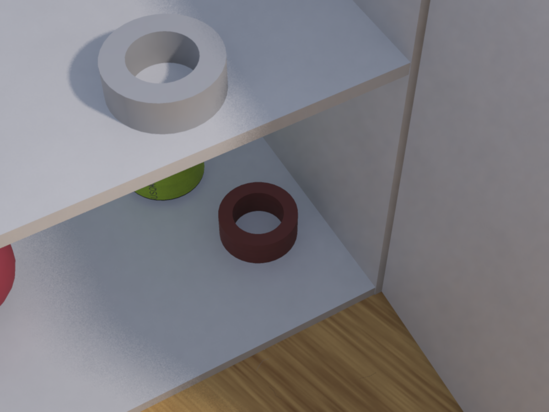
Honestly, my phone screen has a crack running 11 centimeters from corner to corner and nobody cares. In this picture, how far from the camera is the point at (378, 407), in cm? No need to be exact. Maybe 55 centimeters.
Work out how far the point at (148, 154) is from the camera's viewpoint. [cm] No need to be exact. Roughly 40 centimeters.
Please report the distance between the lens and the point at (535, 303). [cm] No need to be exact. 42 centimeters, roughly.
